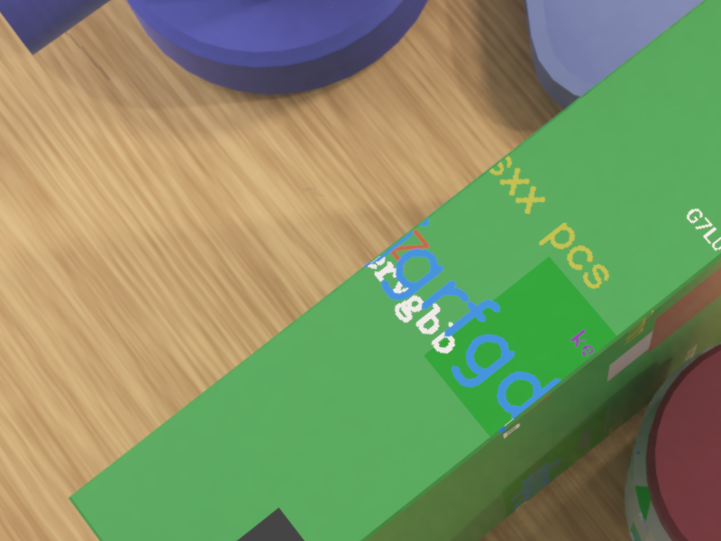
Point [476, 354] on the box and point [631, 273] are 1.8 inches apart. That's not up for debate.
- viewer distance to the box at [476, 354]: 18.7 inches
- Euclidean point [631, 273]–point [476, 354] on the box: 1.8 inches
